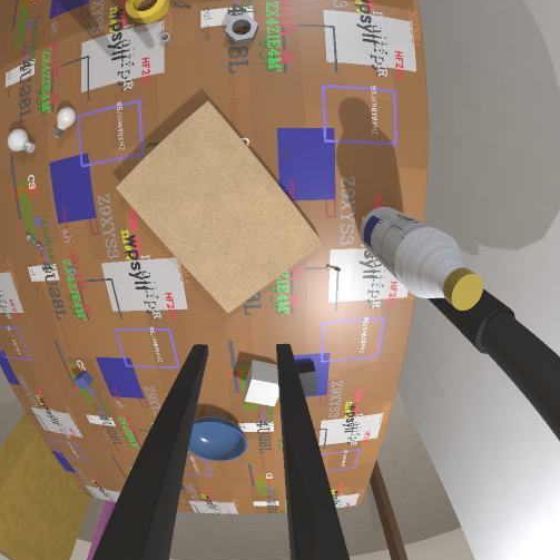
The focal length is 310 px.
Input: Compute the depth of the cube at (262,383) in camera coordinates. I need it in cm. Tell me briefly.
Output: 40 cm or so.
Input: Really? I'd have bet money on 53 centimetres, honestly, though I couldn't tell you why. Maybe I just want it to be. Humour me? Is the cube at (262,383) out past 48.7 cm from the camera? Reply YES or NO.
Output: NO
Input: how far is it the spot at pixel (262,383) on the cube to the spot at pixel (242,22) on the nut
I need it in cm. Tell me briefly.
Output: Estimated: 44.9 cm.
